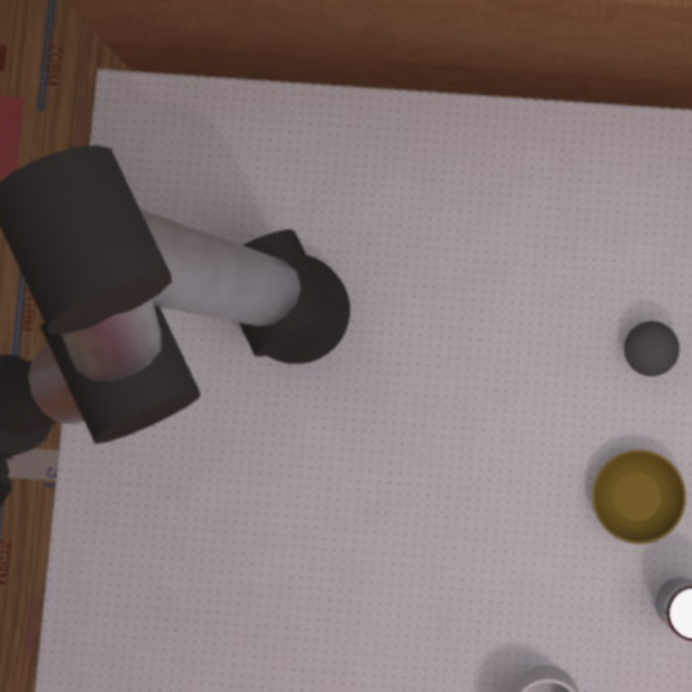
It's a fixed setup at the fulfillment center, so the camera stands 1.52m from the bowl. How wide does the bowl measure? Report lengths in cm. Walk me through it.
Depth ≈ 152.0 cm (as stated)
Opposite edges: (593, 497), (685, 497)
Size in pixels = 685 - 593 = 92 px
Focal length ≈ 1480 px
True size = depth * size in pixels / focal length = 152.0 * 92 / 1480 = 9.4 cm
